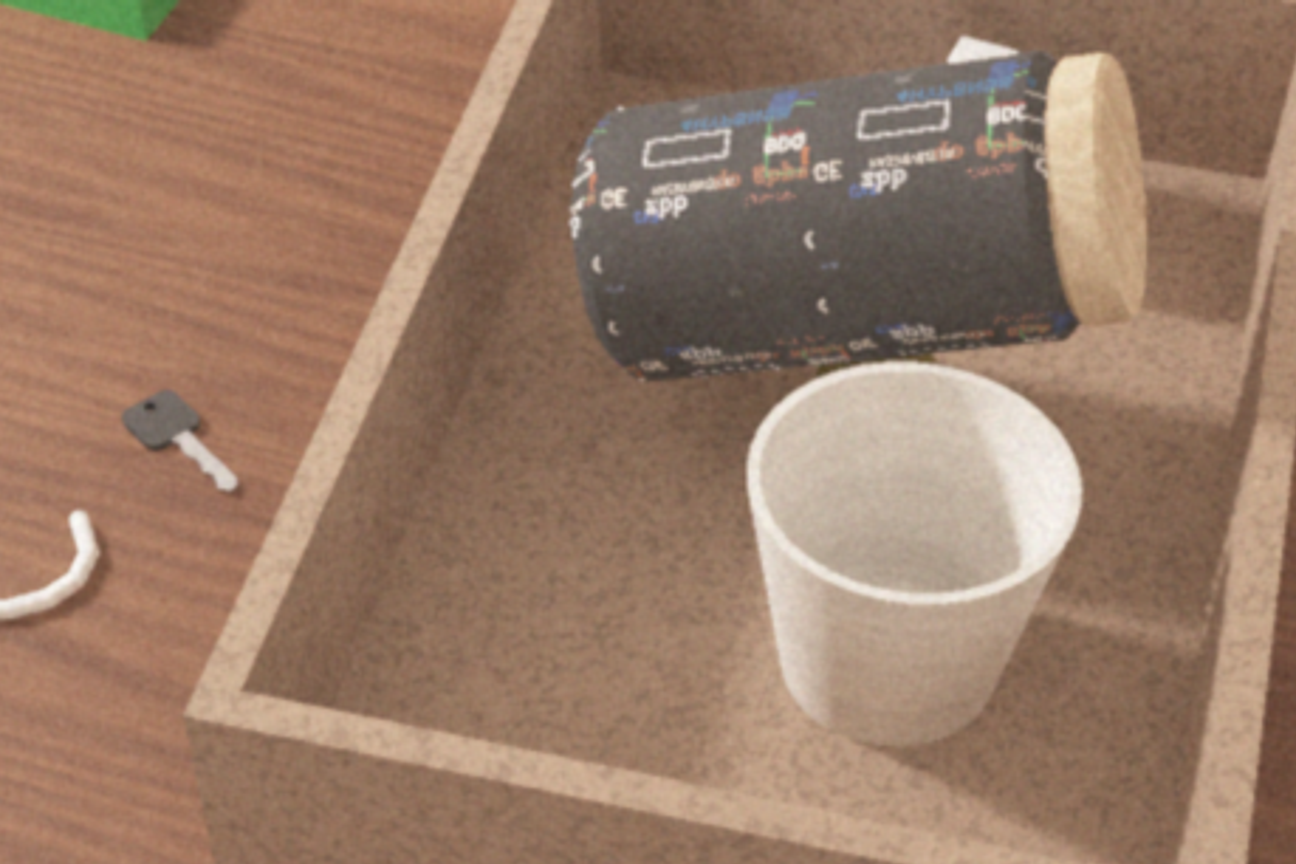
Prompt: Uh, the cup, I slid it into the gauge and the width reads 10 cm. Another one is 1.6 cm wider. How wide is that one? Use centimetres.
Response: It works out to 11.6 cm.

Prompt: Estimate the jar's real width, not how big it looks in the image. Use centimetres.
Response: 9.3 cm wide.

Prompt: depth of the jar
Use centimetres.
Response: 82.9 cm.

